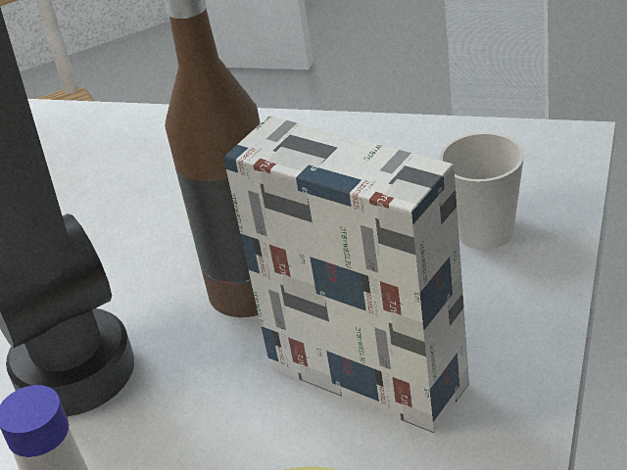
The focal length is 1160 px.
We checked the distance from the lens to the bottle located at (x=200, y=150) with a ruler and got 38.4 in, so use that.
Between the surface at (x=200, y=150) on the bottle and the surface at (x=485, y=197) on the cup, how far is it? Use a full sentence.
The straight-line distance between the surface at (x=485, y=197) on the cup and the surface at (x=200, y=150) on the bottle is 10.8 in.

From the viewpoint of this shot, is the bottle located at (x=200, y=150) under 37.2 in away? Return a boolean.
false

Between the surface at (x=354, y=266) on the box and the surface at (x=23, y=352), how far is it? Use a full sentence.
Measured in 3D, the distance from the surface at (x=354, y=266) on the box to the surface at (x=23, y=352) is 13.4 in.

